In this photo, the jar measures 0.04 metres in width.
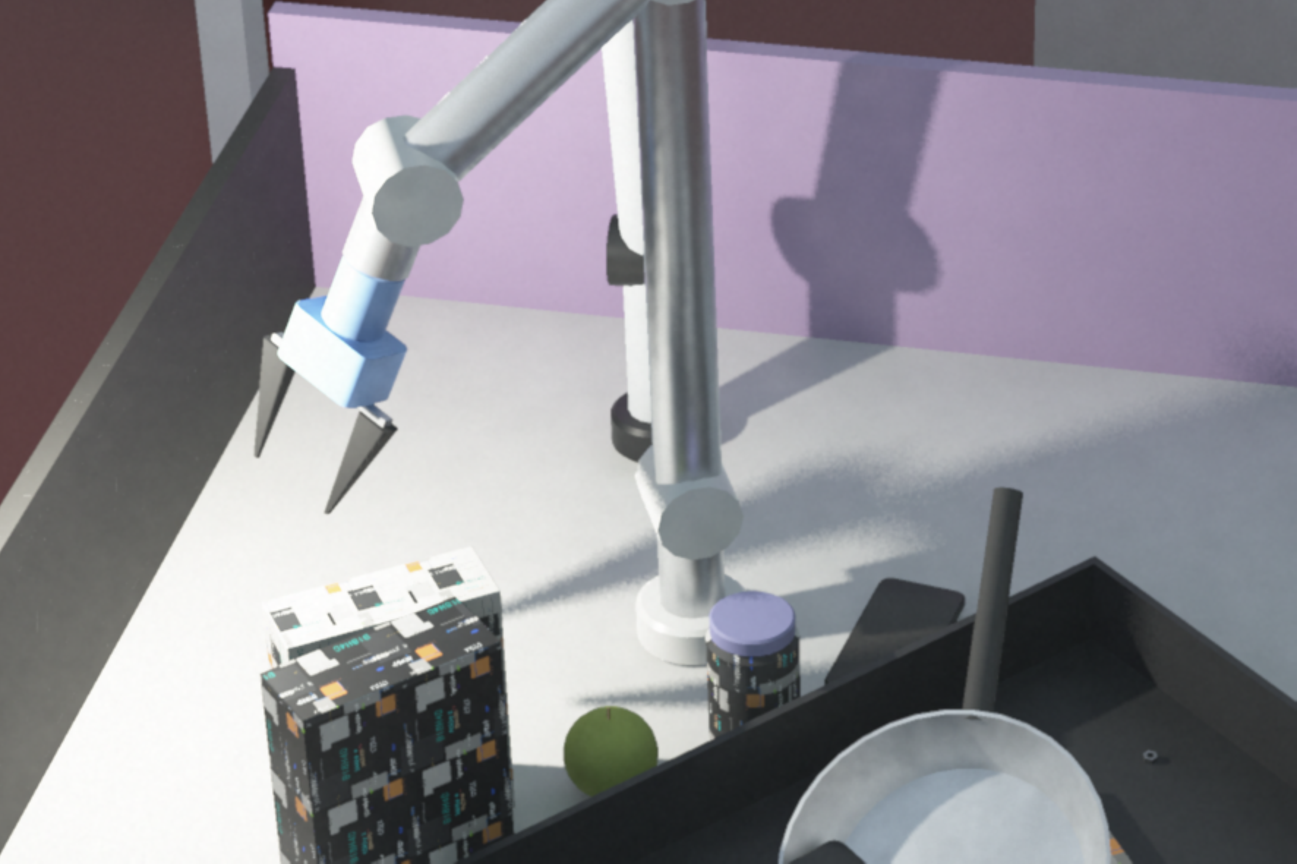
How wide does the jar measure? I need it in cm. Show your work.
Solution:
Real size ≈ 4.0 cm (from the question)
So the width is 4.0 cm.
